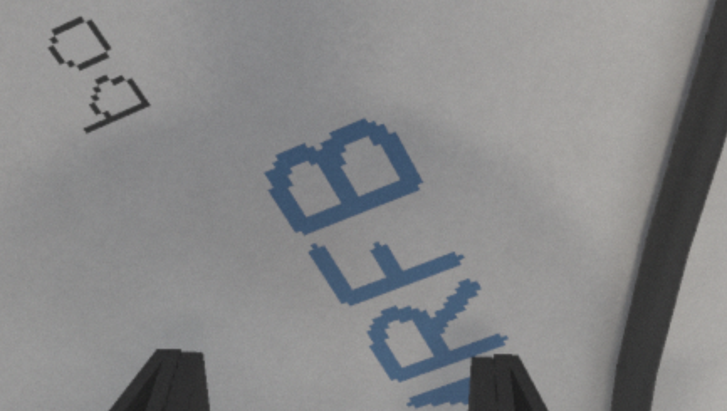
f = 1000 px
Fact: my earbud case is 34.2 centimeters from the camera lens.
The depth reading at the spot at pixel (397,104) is 10.7 centimeters.
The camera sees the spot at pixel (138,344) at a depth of 12.8 centimeters.
